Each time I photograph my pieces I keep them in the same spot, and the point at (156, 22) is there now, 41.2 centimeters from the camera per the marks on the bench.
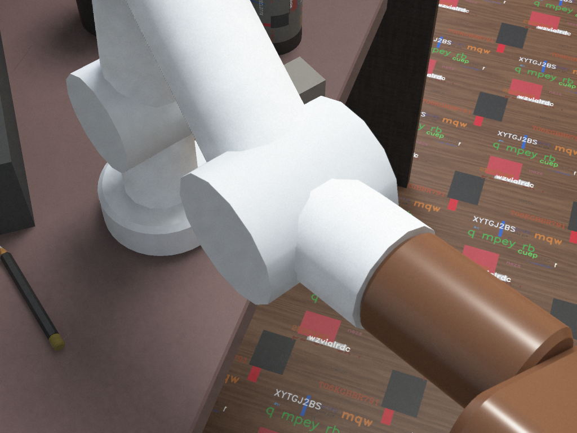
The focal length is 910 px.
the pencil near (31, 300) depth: 60.8 centimeters
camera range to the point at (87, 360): 58.9 centimeters
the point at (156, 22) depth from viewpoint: 41.2 centimeters
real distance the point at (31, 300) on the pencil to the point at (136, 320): 7.1 centimeters
